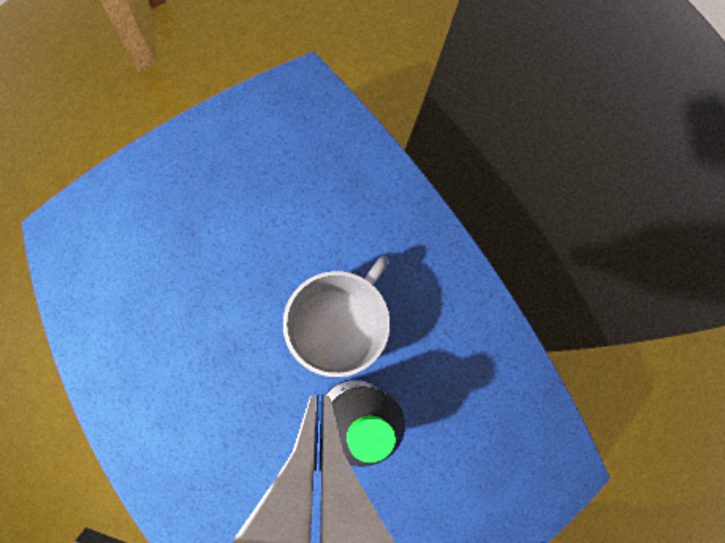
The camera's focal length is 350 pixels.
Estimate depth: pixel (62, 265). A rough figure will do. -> The distance between the lens and pixel (62, 265) is 32 centimetres.
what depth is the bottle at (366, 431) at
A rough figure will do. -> Along the camera's viewing axis, the bottle at (366, 431) is 21 centimetres out.
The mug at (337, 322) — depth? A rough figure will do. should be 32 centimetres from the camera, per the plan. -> The range from the camera to the mug at (337, 322) is 35 centimetres.
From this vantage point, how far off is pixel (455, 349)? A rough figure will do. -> Seen from the camera, pixel (455, 349) lies at a depth of 36 centimetres.
